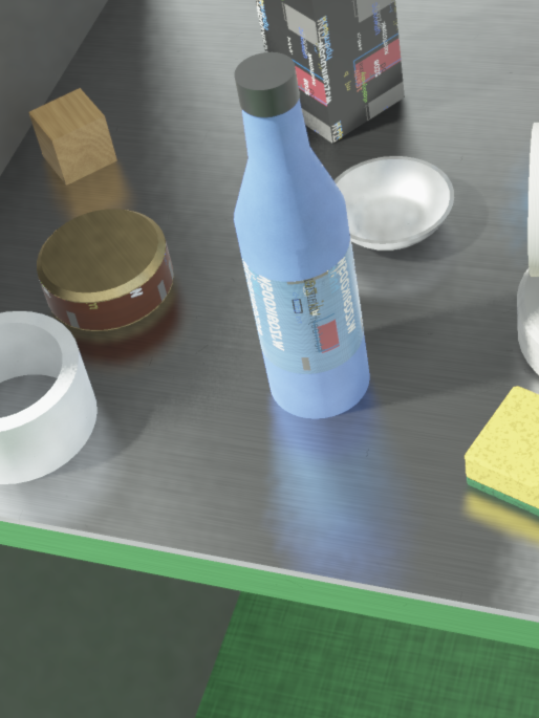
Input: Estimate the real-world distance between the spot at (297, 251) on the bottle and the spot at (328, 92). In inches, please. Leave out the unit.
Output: 10.5
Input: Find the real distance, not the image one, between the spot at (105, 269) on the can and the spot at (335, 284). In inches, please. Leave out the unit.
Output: 7.6
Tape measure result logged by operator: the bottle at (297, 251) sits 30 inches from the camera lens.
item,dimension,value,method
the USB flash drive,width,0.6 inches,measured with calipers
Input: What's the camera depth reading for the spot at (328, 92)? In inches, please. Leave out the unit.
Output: 39.3
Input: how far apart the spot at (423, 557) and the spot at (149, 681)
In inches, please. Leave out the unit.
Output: 30.4
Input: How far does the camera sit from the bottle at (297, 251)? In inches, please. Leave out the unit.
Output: 30
